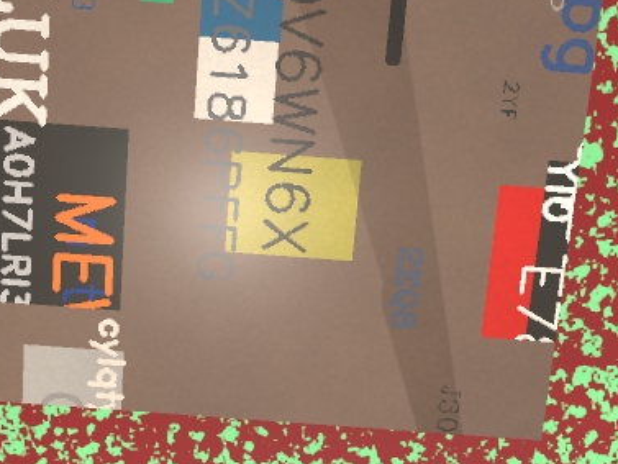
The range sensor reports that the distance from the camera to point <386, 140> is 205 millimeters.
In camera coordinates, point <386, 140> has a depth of 205 millimeters.
